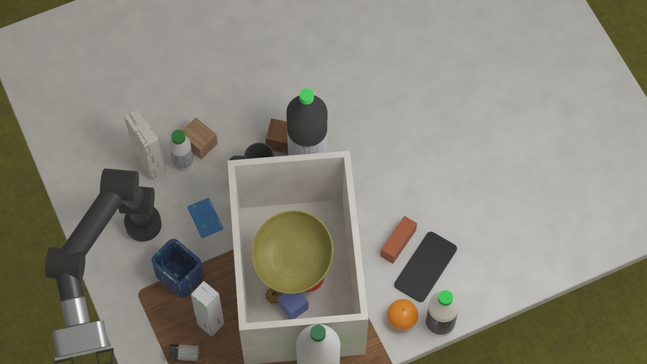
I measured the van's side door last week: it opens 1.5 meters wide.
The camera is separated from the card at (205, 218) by 3.2 meters.
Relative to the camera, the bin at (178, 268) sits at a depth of 3.2 meters.
